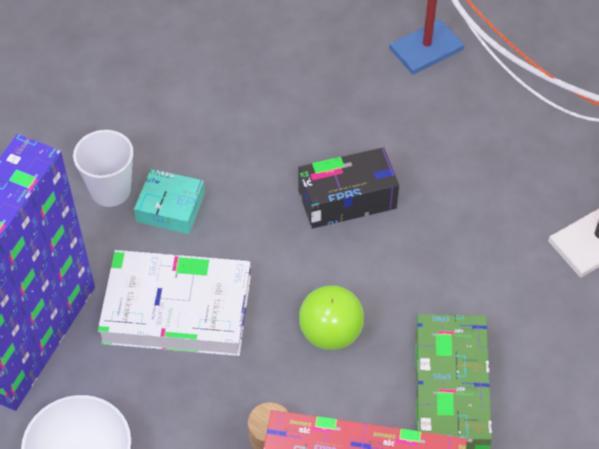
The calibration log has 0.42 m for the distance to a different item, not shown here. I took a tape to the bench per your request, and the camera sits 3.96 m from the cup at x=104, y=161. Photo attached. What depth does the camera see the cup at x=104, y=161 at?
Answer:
It's 3.96 m away.
